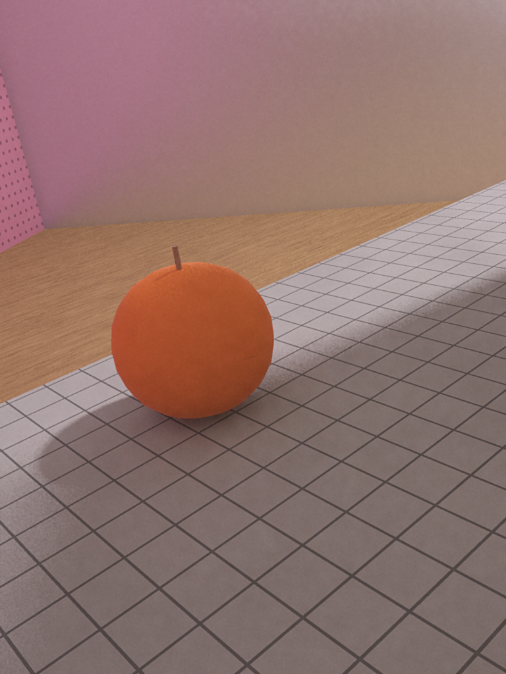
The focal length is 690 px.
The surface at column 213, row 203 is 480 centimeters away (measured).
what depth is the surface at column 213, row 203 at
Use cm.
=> 480 centimeters.
